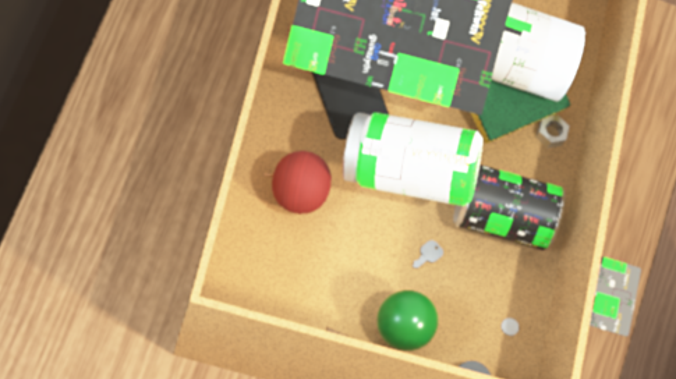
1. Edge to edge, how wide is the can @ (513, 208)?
about 0.07 m
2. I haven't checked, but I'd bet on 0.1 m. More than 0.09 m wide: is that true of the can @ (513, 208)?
no
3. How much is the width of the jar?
about 0.08 m
